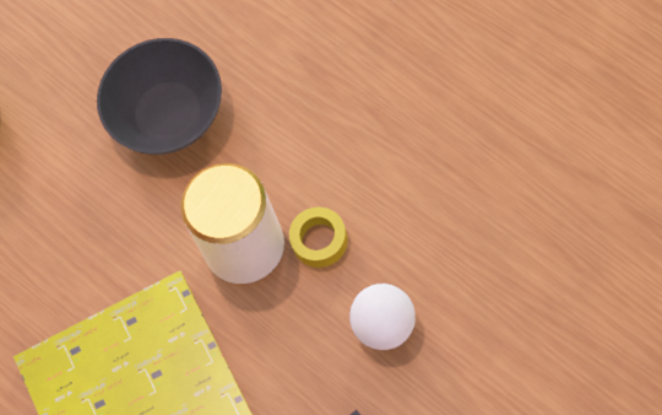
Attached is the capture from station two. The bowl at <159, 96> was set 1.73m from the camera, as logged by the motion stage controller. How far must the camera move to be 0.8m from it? 0.93m
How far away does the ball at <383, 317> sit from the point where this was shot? 1.57m
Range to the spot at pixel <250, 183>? 1.57m
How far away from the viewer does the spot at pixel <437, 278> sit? 1.63m
